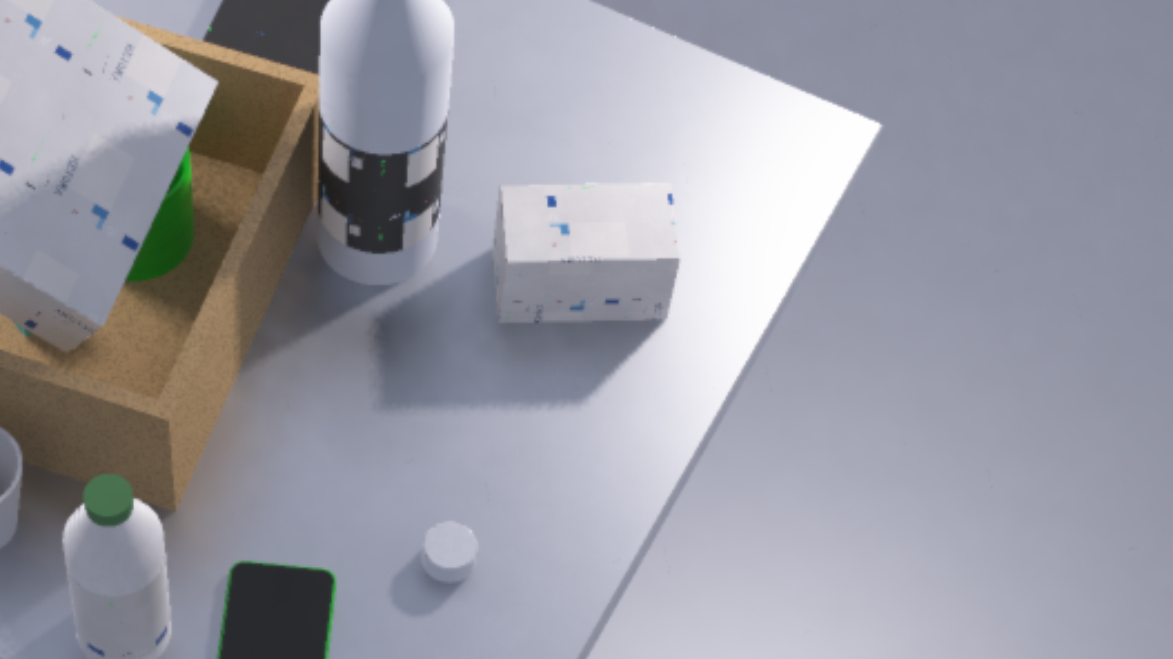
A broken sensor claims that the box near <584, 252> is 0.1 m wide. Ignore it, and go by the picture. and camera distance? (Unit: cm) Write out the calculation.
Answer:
True size ≈ 12.7 cm
Edges: (495, 254), (677, 250)
Apparent size = √((677 - 495)² + (254 - 250)²) = 182 px
Focal length ≈ 2620 px
Distance = focal length · true size / apparent size = 2620 · 12.7 / 182 = 182.8 cm
